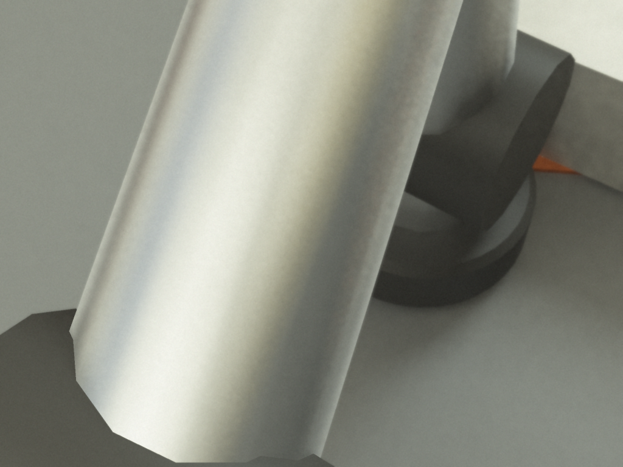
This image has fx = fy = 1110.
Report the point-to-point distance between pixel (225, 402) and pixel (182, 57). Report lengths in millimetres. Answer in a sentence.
I get 80 millimetres.
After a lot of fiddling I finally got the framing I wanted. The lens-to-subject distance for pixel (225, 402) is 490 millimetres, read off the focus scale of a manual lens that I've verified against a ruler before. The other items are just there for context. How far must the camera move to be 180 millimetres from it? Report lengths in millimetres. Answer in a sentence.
That would be 310 millimetres.
